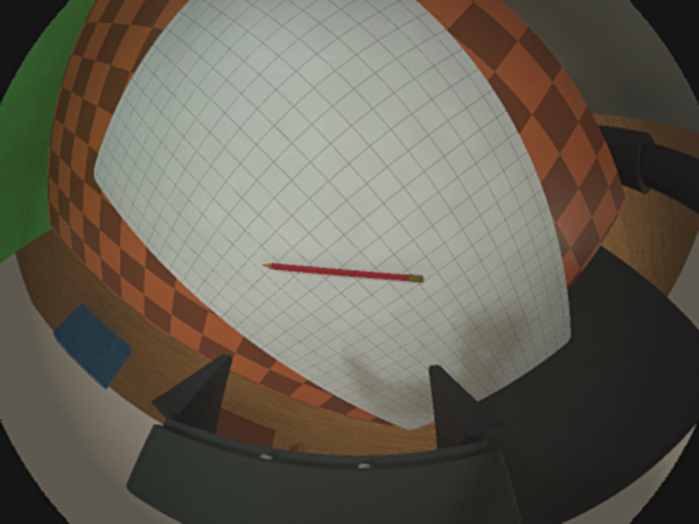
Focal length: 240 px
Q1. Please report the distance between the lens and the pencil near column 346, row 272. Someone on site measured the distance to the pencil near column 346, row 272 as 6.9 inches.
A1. 6.9 inches.

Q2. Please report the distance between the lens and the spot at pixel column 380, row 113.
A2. 5 inches.

